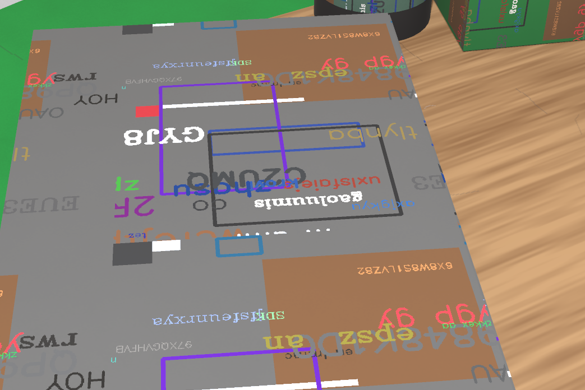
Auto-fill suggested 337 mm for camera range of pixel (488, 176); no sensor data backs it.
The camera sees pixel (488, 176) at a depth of 397 mm.
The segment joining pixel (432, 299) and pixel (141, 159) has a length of 114 mm.
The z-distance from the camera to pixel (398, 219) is 345 mm.
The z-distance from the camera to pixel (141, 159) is 368 mm.
